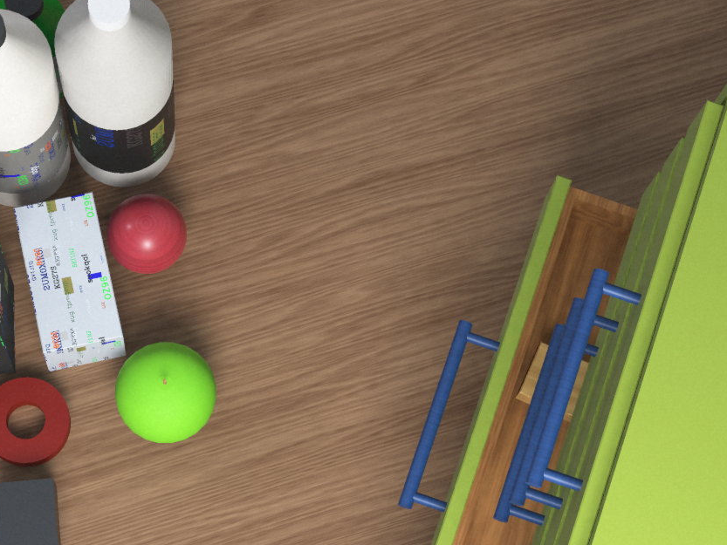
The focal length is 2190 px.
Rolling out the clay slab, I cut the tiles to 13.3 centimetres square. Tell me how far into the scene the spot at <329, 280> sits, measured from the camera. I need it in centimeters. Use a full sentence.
Measured from the camera, the spot at <329, 280> is 185 cm away.
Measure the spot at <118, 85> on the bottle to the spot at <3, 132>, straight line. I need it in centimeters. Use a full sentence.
The straight-line distance between the spot at <118, 85> on the bottle and the spot at <3, 132> is 10 cm.
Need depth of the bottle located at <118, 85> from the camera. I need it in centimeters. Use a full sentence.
Seen from the camera, the bottle located at <118, 85> lies at a depth of 162 cm.
